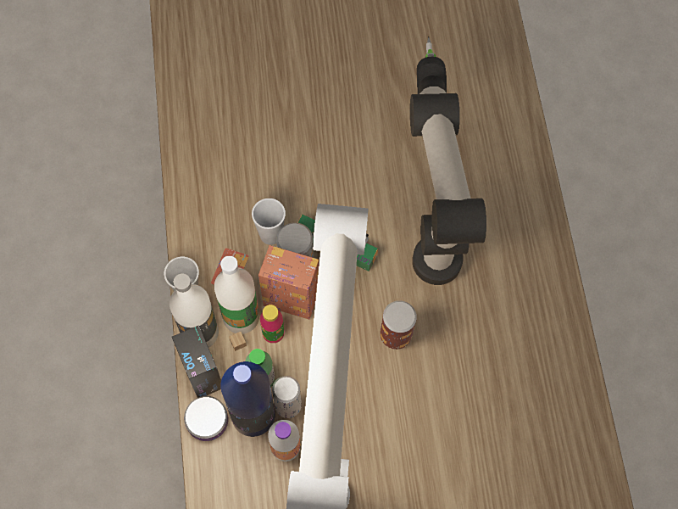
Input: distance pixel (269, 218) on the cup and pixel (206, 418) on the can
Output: around 1.5 ft
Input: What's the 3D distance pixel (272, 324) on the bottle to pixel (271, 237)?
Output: around 0.7 ft
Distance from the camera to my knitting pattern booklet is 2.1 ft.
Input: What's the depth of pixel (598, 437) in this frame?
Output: around 6.8 ft
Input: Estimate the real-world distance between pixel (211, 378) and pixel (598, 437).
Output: around 2.6 ft
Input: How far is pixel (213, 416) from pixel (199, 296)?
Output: around 0.9 ft
